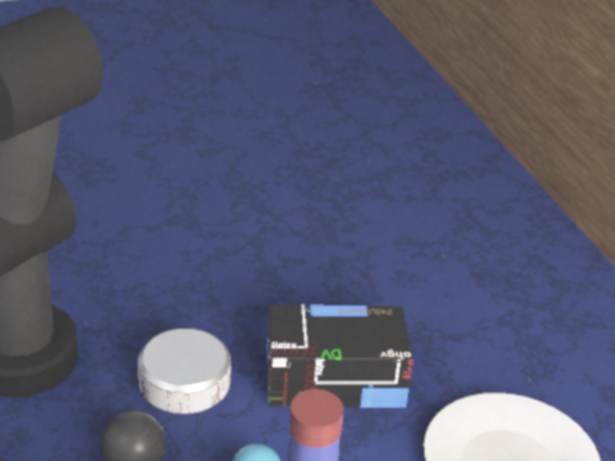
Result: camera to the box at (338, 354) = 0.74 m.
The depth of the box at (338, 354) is 0.74 m.
